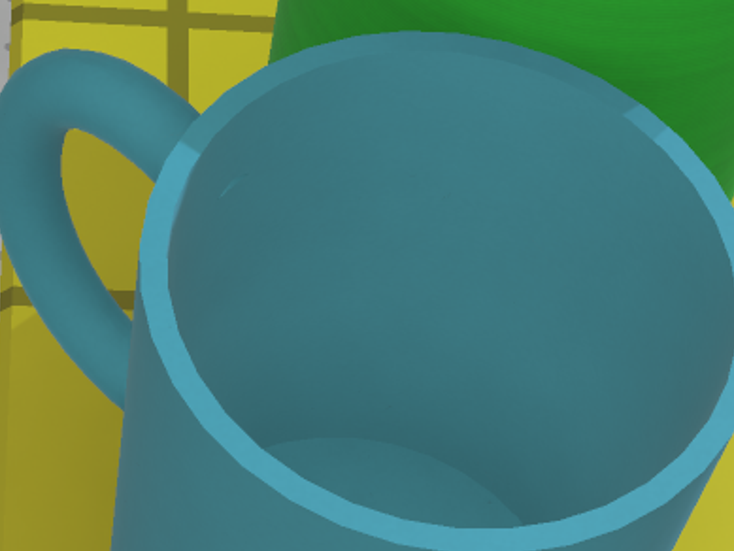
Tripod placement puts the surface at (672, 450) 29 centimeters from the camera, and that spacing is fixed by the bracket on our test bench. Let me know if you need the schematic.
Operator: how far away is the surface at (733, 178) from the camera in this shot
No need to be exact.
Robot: about 33 centimeters
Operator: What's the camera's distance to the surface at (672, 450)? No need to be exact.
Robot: 29 centimeters
